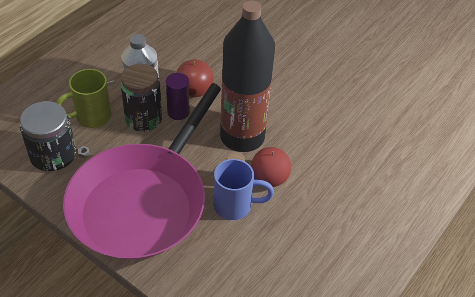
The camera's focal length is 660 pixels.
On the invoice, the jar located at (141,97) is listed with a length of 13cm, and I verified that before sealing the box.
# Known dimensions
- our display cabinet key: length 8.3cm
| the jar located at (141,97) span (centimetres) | 13 |
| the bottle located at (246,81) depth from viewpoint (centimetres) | 109 |
